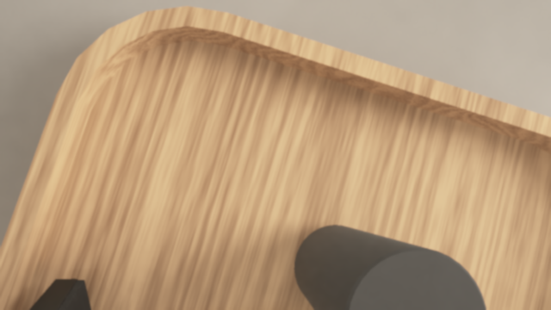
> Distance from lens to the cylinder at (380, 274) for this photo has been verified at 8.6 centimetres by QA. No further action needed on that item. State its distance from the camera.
8.6 centimetres.
